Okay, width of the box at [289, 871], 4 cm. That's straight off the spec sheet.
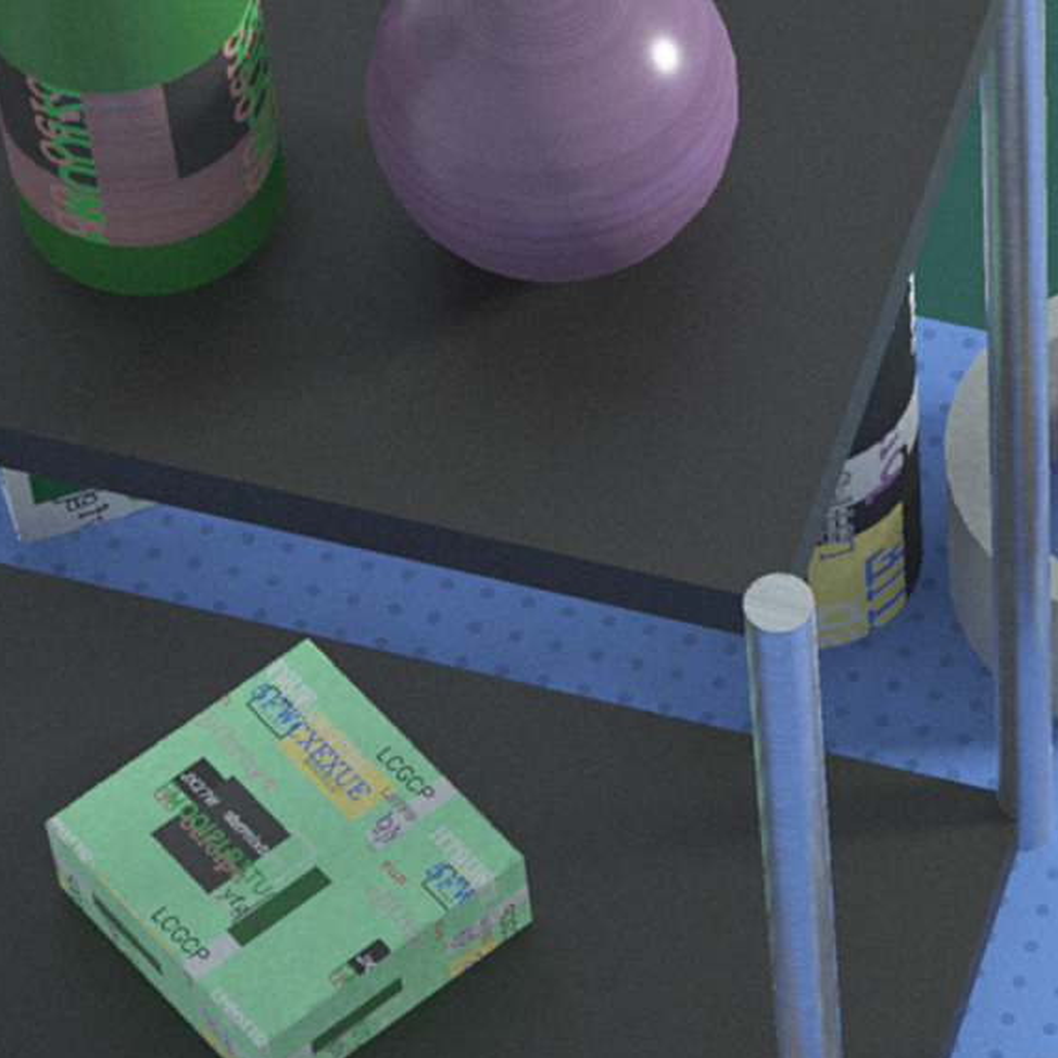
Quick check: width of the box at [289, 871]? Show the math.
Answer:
True size = 4.0 cm (as stated)
Answer: 4.0 cm
